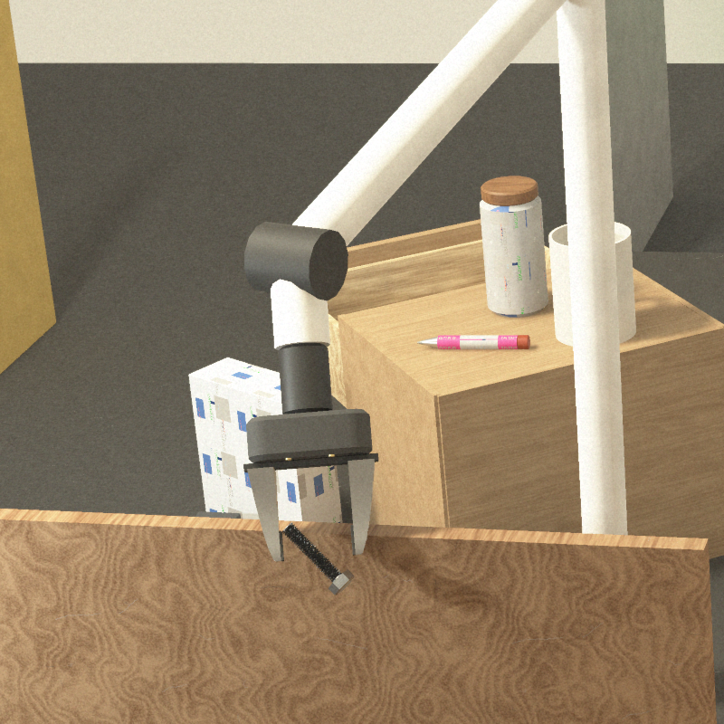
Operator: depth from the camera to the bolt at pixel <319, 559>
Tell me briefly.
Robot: Looks like 2.02 m.
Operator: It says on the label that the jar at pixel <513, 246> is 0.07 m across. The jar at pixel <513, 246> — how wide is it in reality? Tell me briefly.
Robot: Using the given value, 0.07 m.
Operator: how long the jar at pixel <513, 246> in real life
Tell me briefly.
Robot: 0.16 m.
